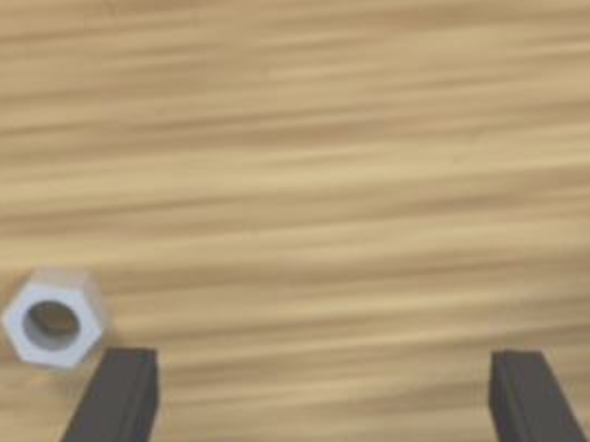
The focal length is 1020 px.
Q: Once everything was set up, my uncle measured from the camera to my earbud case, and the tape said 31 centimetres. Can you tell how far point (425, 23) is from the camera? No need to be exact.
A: 21 centimetres
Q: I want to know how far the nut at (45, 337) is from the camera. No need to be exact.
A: 23 centimetres
